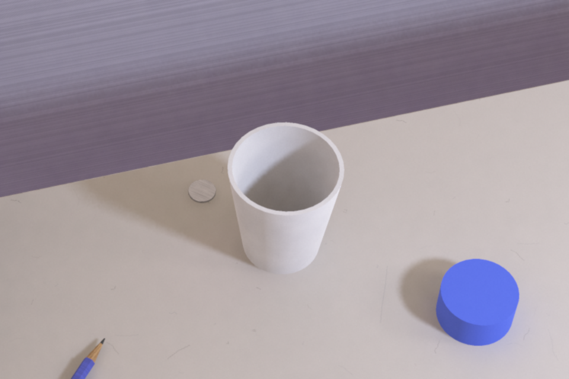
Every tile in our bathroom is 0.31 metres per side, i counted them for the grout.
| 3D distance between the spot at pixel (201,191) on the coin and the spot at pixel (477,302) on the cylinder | 0.216 metres |
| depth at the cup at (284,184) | 1.056 metres |
